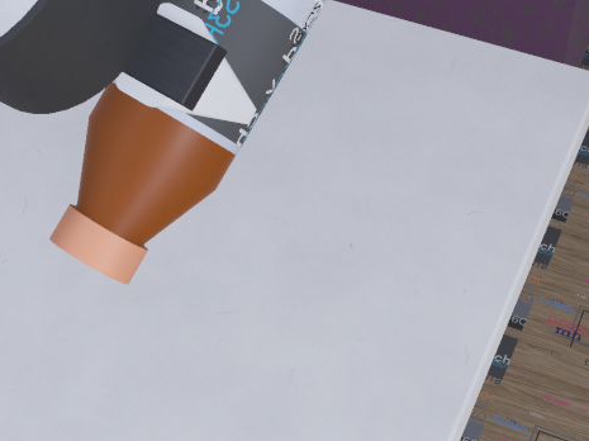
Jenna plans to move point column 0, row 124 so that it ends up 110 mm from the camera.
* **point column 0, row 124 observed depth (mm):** 886
